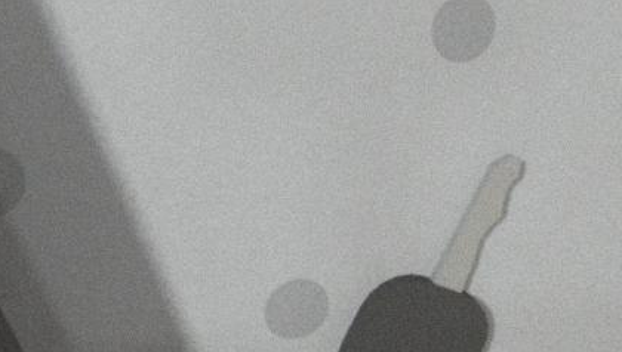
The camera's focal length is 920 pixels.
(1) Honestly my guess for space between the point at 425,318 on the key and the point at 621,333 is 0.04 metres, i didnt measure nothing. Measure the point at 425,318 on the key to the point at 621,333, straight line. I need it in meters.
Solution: 0.05
